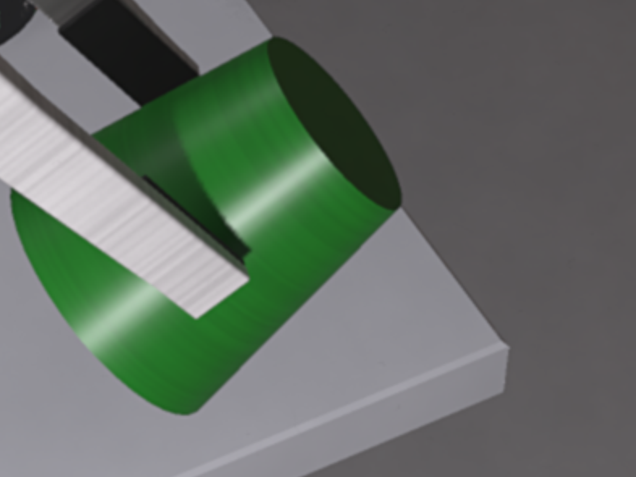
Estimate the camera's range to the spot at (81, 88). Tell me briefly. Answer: 1214 millimetres.
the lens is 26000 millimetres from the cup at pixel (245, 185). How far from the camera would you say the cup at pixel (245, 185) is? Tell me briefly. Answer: Roughly 826 millimetres. The 26000 millimetres figure must have the wrong number or unit.
